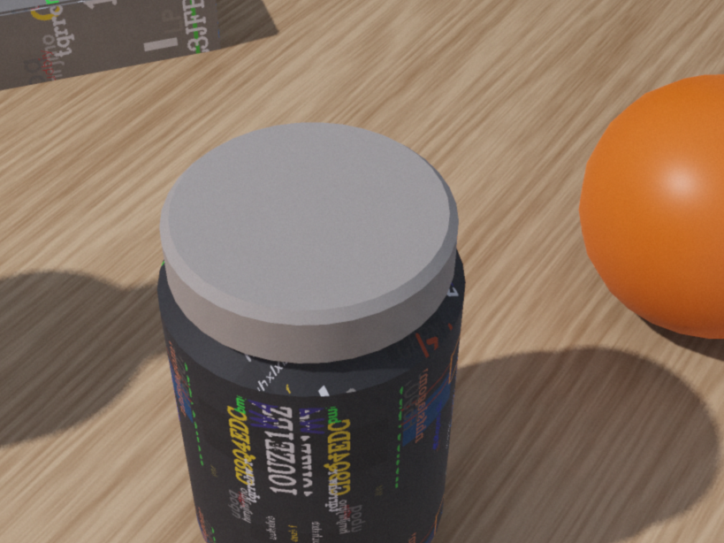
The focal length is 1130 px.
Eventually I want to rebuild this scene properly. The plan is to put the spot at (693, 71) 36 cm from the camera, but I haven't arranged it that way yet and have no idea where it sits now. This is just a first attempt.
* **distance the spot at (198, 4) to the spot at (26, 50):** 6.9 cm.
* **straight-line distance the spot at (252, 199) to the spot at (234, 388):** 3.9 cm.
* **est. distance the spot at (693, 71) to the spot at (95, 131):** 23.7 cm.
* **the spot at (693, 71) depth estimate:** 45.5 cm.
